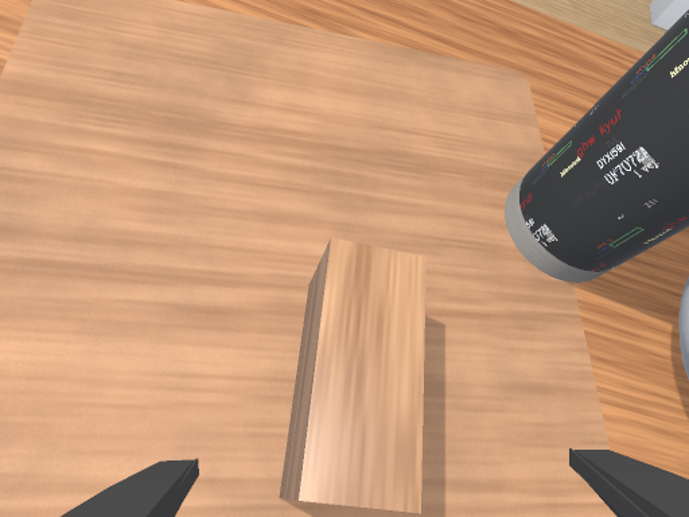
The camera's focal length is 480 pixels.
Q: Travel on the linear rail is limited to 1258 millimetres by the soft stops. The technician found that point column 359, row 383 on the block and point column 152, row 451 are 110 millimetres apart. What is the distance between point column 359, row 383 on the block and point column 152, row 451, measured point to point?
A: 110 millimetres
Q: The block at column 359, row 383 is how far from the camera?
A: 209 millimetres
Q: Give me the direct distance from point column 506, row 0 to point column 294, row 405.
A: 429 millimetres
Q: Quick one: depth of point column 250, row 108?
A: 336 millimetres
